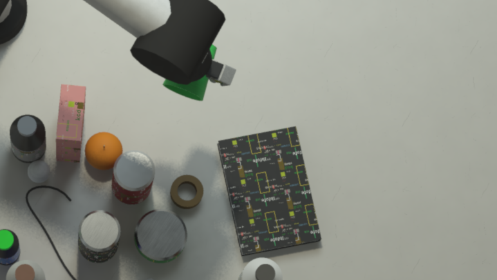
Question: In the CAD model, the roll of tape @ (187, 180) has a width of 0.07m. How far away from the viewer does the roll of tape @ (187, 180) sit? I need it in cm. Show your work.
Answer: True size ~ 7.0 cm (given)
Edge pixels: (170, 191), (203, 191)
Size in pixels = 203 - 170 = 33 px
Focal length ~ 1740 px
Depth = focal length * true size / size in pixels = 1740 * 7.0 / 33 = 369.1 cm
